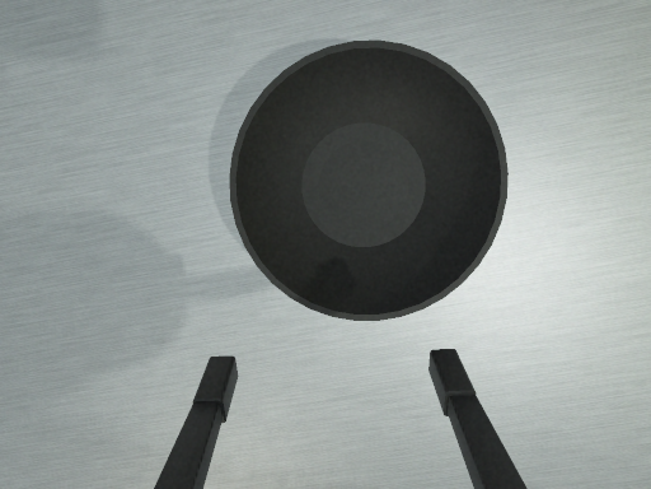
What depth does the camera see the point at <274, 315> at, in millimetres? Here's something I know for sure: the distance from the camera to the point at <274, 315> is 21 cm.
210mm
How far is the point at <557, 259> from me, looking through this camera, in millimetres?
198mm
